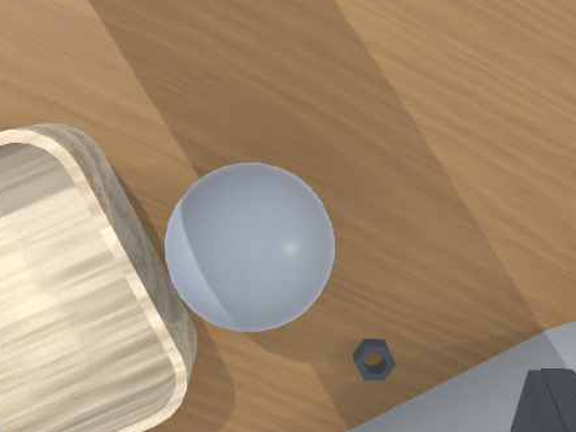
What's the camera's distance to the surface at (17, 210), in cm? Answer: 19.3 centimetres from the camera.
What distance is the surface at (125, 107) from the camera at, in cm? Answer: That's 19 centimetres.
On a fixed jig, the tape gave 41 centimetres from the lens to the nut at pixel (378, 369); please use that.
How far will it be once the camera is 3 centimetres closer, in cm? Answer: That would be 38 centimetres.
